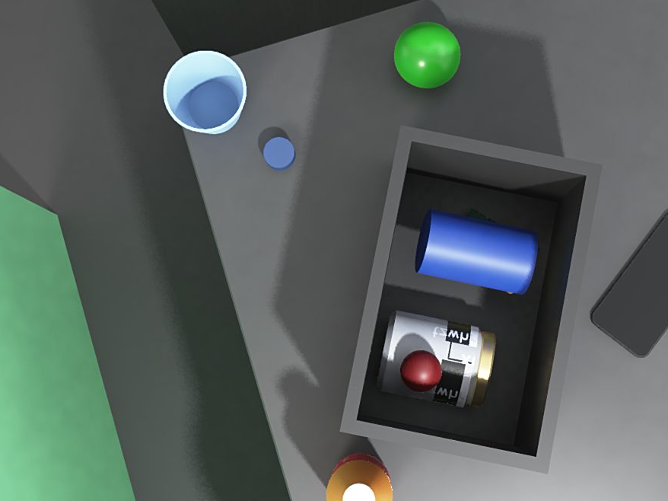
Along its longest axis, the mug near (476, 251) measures 0.12 m.
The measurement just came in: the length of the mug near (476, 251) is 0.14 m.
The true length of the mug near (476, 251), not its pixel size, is 0.14 m.
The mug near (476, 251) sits 1.67 m from the camera.
